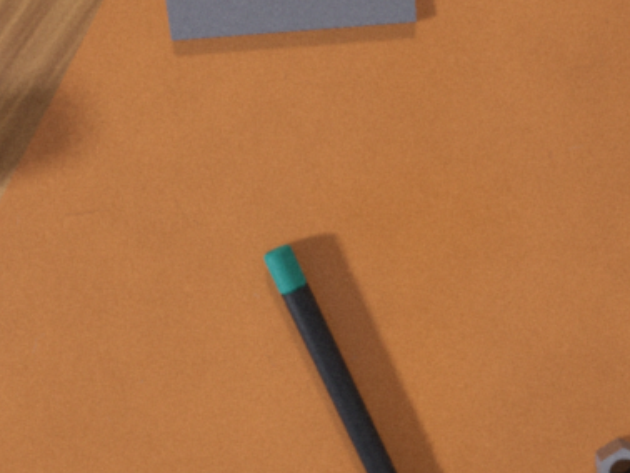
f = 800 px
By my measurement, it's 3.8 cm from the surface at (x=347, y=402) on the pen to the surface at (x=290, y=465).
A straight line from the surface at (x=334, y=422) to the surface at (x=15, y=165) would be 13.8 cm long.
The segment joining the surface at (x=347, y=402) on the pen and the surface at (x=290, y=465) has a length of 3.8 cm.
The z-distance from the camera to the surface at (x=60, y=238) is 28.1 cm.
